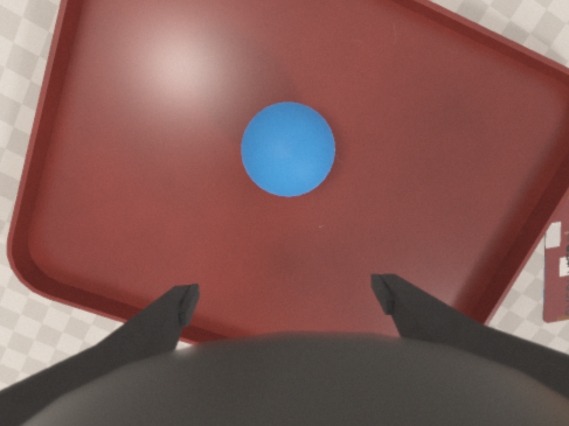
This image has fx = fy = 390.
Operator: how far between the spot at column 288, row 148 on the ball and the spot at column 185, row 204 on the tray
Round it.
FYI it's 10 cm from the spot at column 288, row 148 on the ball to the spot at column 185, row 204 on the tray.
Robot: 10 cm
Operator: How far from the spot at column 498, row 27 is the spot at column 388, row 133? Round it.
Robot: Straight line: 9 cm.
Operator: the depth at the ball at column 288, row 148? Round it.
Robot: 21 cm.
